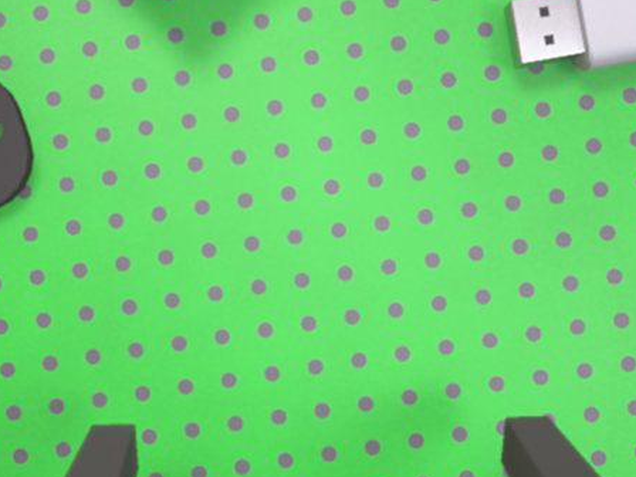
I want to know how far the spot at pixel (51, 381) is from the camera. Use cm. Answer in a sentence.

I'd say 13.5 cm.

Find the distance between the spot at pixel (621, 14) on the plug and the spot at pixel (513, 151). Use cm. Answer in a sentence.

It comes to 3 cm.

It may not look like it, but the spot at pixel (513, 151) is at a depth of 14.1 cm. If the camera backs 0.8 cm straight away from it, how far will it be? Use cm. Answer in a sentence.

That would be 14.9 cm.

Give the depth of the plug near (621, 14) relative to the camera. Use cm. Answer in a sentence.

It's 13.5 cm away.

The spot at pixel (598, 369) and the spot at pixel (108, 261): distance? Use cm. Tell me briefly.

9.7 cm

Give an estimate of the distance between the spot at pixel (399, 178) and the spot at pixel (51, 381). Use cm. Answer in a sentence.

It comes to 7.8 cm.

